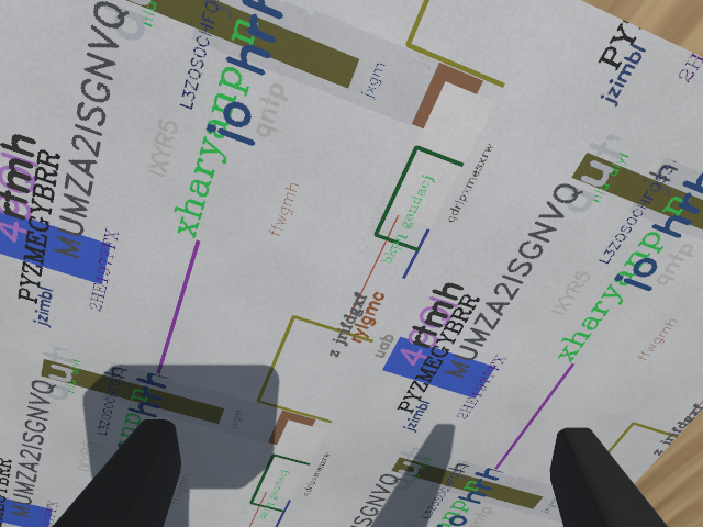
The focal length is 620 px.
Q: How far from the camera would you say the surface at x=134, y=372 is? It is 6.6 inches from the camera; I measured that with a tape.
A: 6.6 inches
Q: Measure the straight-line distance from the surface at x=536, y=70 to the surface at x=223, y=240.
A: 3.1 inches
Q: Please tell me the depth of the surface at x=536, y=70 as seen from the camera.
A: 4.9 inches
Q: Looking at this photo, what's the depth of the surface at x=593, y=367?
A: 6.5 inches
